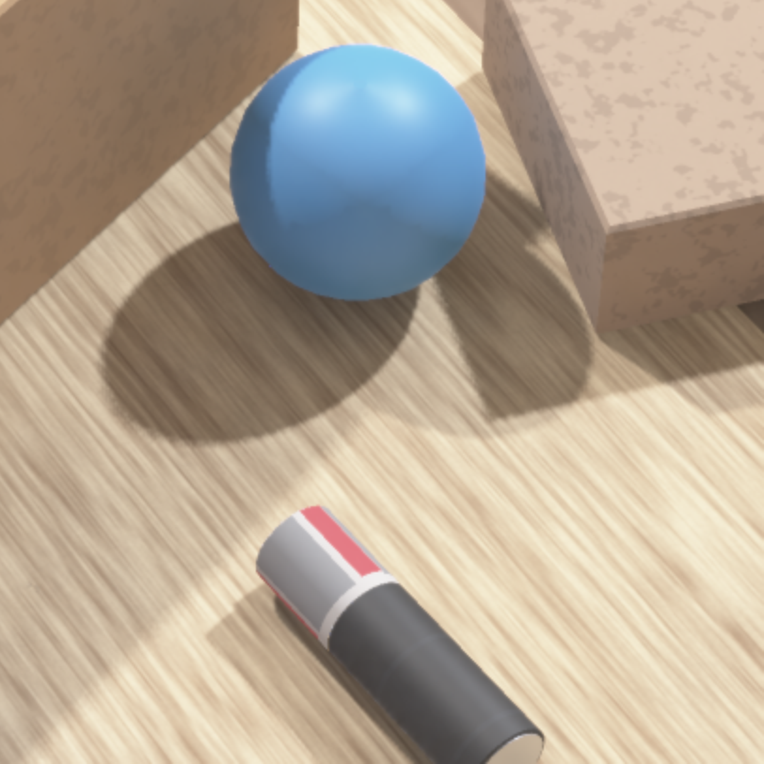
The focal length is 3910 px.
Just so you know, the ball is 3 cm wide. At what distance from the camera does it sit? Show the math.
Physical span ≈ 3.0 cm (your figure)
Edge pixels: (267, 262), (447, 82)
Span in pixels = sqrt((447 - 267)^2 + (262 - 82)^2) = 255 px
Distance = focal length * physical span / span in pixels = 3910 * 3.0 / 255 = 46.0 cm
